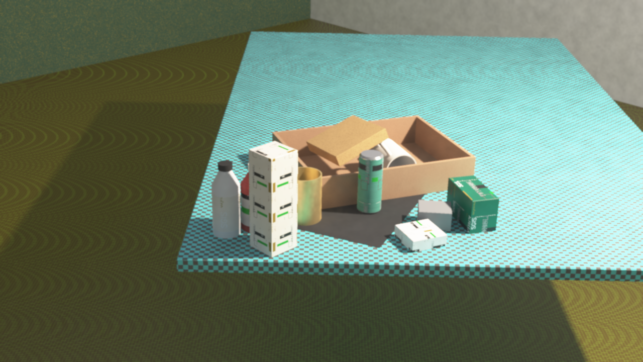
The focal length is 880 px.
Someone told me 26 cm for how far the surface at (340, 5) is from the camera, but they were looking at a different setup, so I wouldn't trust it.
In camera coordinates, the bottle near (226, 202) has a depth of 178 cm.
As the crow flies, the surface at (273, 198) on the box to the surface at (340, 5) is 457 cm.
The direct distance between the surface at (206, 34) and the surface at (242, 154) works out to 365 cm.
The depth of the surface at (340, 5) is 609 cm.
